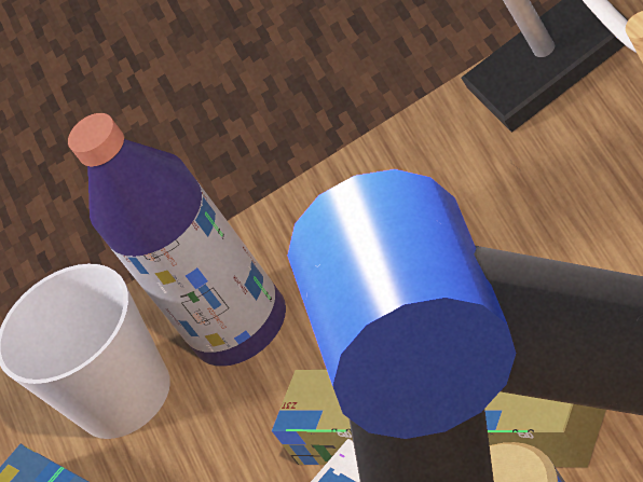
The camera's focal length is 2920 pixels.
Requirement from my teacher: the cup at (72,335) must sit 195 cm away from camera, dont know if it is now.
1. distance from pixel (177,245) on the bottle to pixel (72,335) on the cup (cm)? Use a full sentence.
Going straight from pixel (177,245) on the bottle to pixel (72,335) on the cup covers 14 cm.
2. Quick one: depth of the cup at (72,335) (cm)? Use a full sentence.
The cup at (72,335) is at a depth of 185 cm.
